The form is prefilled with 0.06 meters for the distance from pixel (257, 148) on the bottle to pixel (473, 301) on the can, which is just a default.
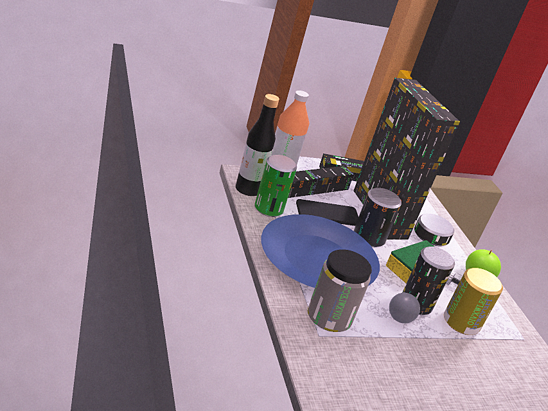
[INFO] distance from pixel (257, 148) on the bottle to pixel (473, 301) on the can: 0.54 meters
